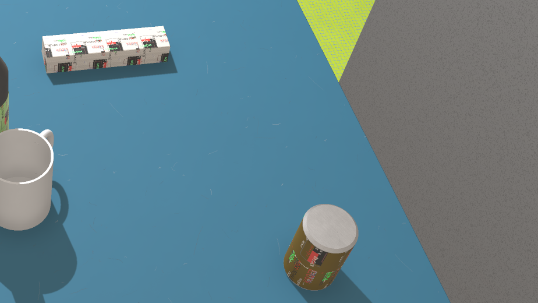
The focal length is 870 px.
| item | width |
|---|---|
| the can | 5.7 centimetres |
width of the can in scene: 5.7 centimetres
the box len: 16.3 centimetres
